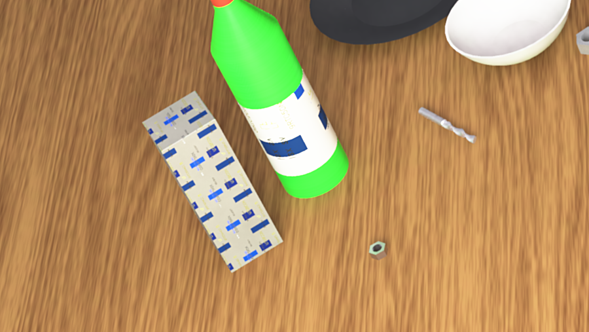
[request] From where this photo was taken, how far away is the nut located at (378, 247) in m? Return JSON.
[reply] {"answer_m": 2.87}
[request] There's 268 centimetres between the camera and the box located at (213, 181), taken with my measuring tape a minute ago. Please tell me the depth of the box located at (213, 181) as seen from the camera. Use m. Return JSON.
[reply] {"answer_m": 2.68}
